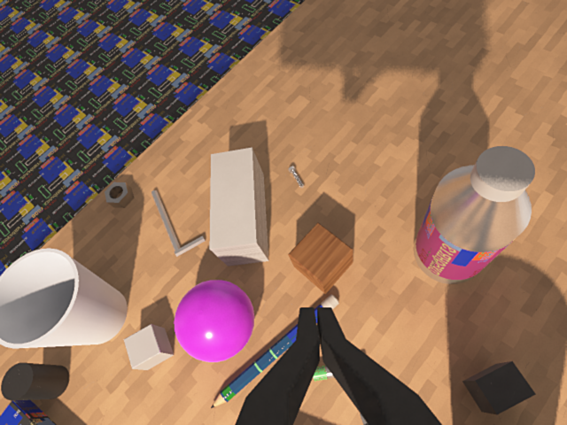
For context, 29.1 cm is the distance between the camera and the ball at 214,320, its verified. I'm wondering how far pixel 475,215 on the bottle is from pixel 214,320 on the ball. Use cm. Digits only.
20.2
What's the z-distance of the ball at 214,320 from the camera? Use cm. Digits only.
29.1
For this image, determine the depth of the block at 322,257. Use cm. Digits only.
32.4
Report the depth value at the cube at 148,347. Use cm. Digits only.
33
